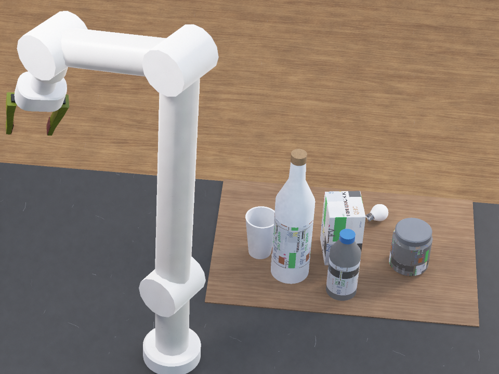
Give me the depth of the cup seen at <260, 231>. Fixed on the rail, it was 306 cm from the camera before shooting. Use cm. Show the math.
Depth = 306.0 cm (from the question)
There's nothing to calculate: the depth is 306.0 cm.
